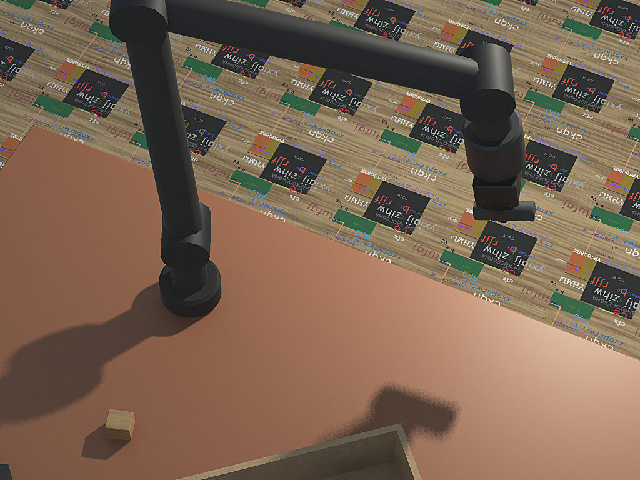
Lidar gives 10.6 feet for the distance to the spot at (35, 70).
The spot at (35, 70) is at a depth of 10.6 feet.
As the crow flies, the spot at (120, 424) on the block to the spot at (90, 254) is 0.9 feet.
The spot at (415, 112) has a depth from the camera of 10.4 feet.
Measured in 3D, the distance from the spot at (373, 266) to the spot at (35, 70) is 4.4 feet.
